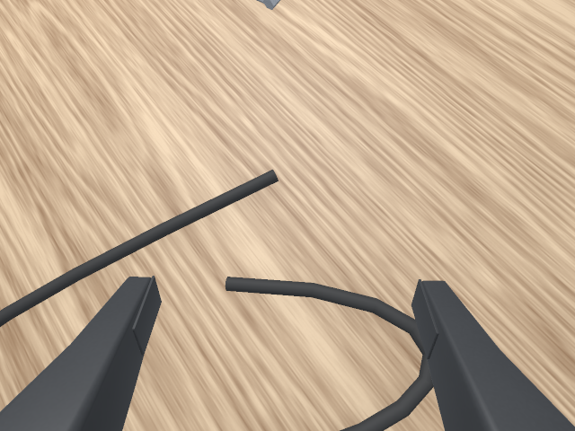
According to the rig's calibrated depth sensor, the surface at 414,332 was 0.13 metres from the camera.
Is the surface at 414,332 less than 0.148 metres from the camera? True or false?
true
